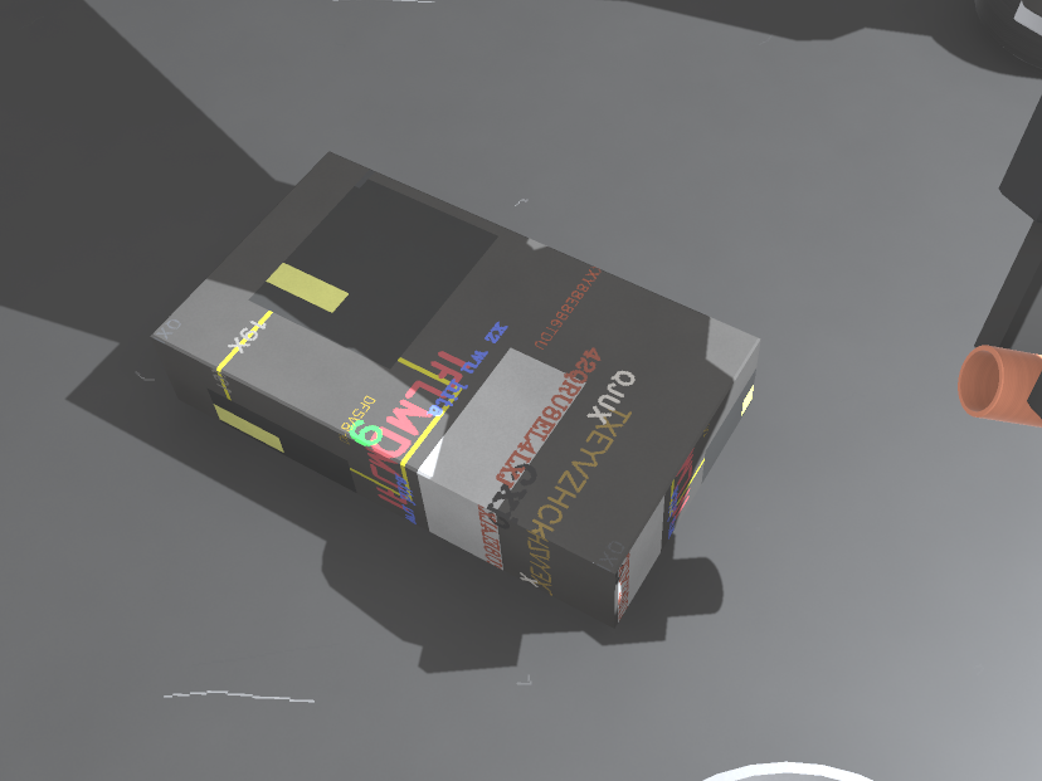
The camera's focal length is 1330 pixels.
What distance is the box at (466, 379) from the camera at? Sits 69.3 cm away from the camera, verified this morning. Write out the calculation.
Depth ≈ 69.3 cm (your figure)
Answer: 69.3 cm
